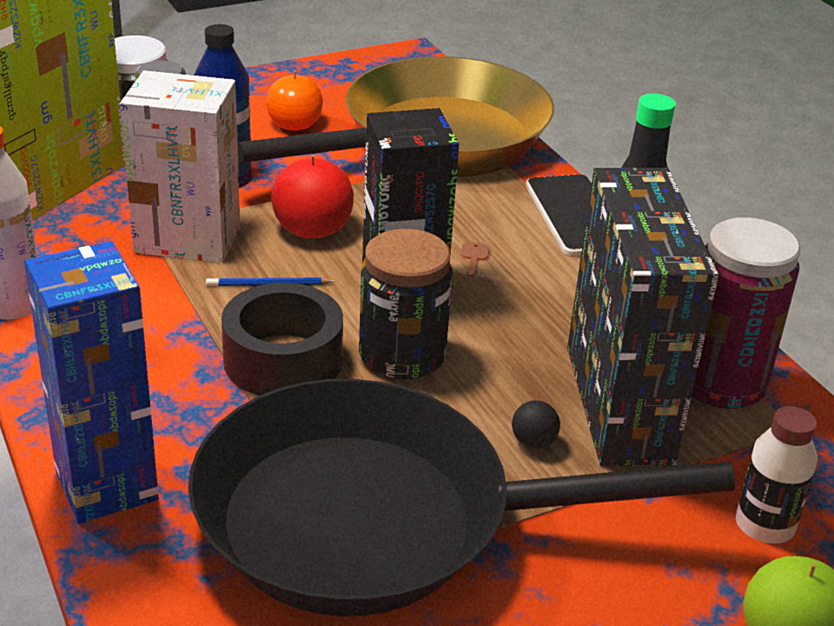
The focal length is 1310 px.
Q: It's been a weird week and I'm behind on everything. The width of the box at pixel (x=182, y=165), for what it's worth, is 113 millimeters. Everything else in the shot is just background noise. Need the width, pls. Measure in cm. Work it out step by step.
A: Actual size = 11.3 cm (your figure)
There's nothing to calculate: the width is 11.3 cm.
